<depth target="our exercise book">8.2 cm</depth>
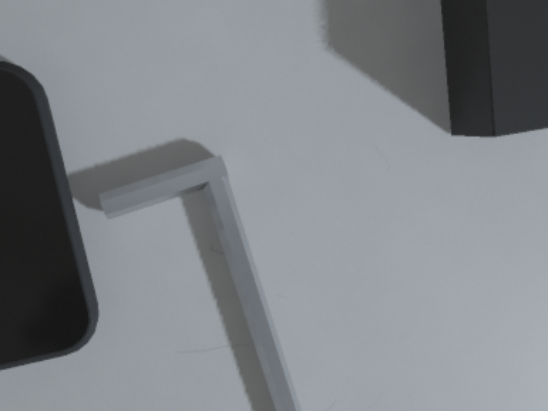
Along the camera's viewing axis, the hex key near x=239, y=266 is 16.3 cm out.
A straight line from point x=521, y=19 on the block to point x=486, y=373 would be 9.8 cm long.
